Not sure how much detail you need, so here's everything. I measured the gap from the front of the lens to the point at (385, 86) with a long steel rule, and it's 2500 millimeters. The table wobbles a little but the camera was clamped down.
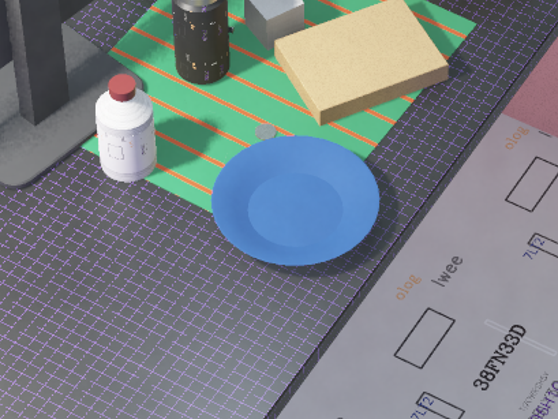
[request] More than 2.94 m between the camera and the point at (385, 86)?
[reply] no
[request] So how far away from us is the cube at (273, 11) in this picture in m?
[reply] 2.54 m
